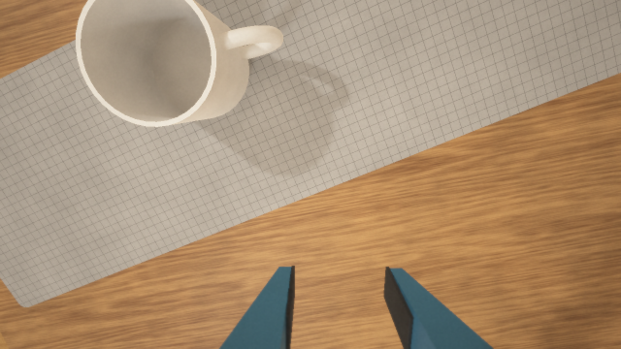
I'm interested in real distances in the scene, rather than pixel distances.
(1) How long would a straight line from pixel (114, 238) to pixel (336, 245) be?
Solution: 21.9 cm.
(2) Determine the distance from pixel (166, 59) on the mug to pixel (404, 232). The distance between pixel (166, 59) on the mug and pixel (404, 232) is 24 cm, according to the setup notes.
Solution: 24 cm.
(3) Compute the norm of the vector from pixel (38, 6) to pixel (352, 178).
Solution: 27.9 cm.
